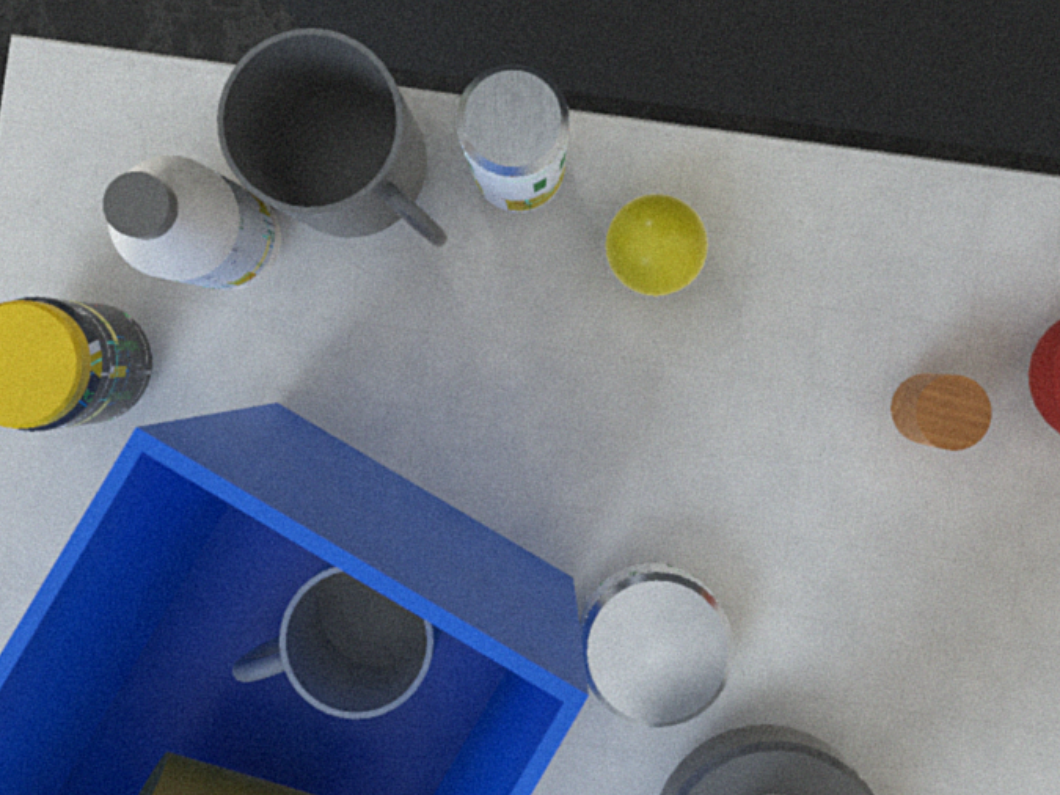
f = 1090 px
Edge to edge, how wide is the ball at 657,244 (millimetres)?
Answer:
54 millimetres
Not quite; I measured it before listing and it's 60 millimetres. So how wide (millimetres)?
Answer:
60 millimetres
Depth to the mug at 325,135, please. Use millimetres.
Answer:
702 millimetres
